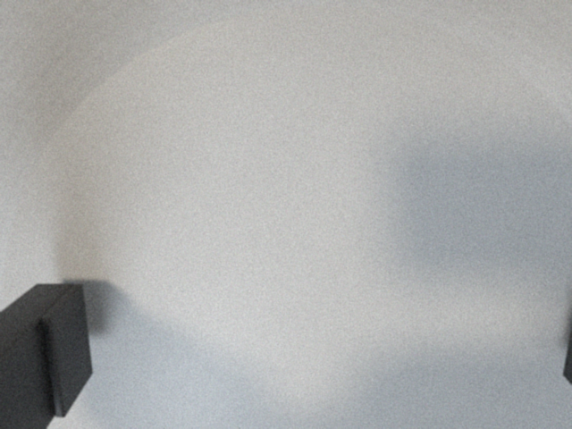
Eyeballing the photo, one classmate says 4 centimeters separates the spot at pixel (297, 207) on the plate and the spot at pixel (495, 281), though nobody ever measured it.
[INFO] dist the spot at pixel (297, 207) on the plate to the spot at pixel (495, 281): 5 centimeters
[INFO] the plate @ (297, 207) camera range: 11 centimeters
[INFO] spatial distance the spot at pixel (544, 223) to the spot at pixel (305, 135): 6 centimeters
